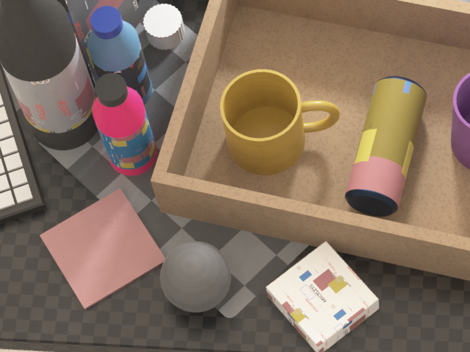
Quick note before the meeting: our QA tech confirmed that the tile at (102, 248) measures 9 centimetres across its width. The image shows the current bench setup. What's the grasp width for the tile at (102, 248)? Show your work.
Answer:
Real span ≈ 9.0 cm (as stated)
No estimate is needed, so the answer is 9.0 cm.
